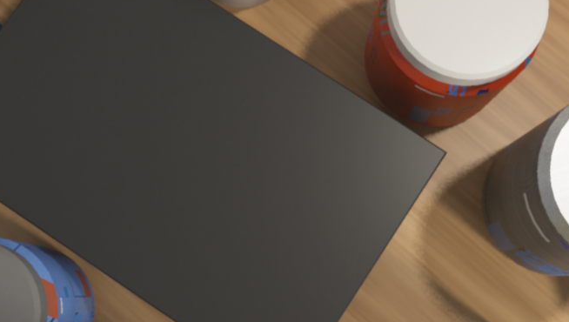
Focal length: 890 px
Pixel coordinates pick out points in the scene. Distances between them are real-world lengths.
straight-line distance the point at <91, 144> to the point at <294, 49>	0.13 m
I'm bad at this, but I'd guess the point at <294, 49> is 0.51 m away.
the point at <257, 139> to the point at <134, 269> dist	0.08 m
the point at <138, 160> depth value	0.39 m
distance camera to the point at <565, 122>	0.35 m
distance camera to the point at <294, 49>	0.47 m
